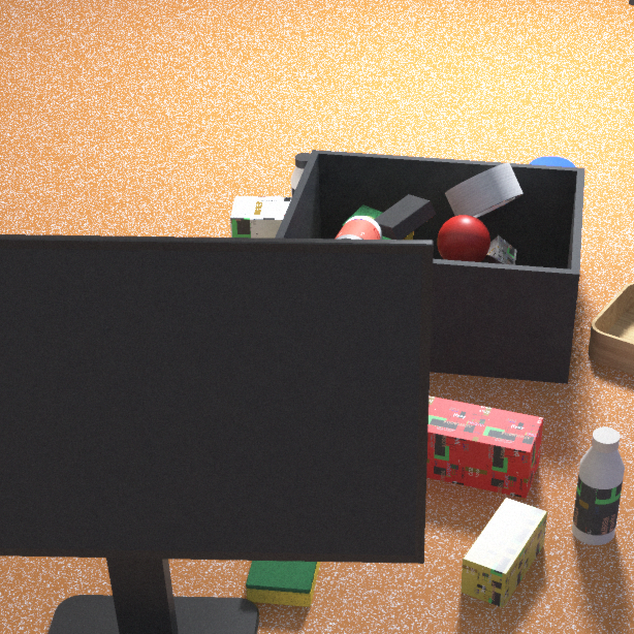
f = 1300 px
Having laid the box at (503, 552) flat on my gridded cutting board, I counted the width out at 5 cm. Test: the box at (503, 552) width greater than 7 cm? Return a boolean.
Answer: false
